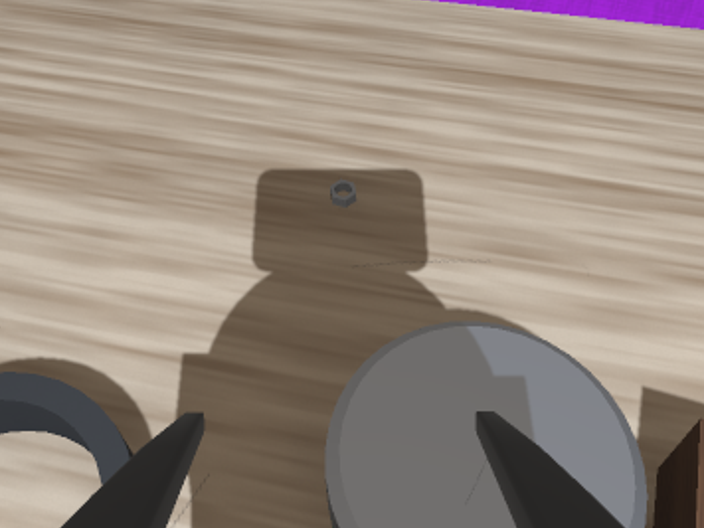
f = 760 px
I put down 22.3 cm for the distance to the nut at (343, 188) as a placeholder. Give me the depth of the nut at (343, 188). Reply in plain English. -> About 30.4 cm from the camera.
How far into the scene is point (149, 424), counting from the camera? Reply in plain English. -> I'd say 25.1 cm.
